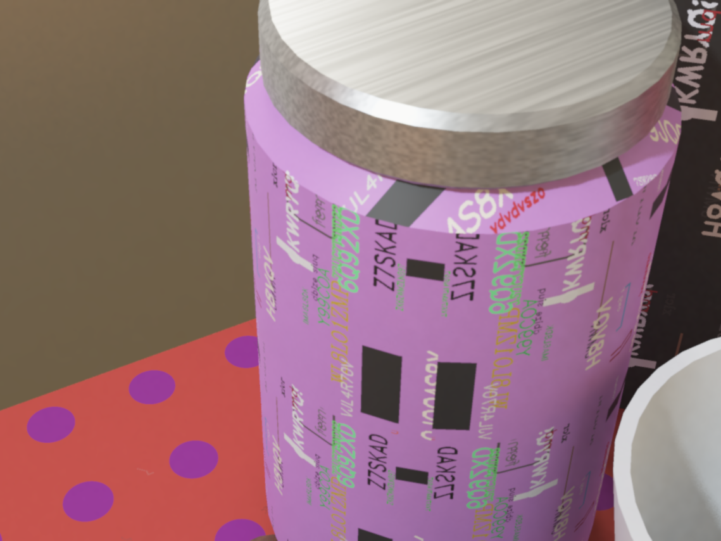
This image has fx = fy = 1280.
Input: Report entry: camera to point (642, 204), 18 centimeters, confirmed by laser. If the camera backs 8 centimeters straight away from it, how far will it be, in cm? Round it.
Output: 26 centimeters
